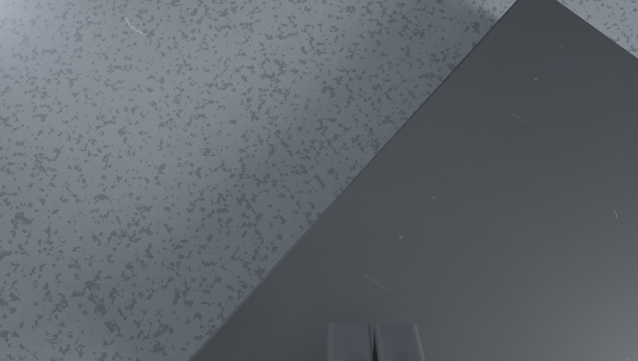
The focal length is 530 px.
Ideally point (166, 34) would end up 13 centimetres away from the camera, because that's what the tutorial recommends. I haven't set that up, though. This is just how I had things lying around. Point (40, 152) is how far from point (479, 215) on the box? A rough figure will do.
Approximately 15 centimetres.
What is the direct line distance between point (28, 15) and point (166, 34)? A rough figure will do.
Approximately 5 centimetres.
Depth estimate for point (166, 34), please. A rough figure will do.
It's 21 centimetres away.
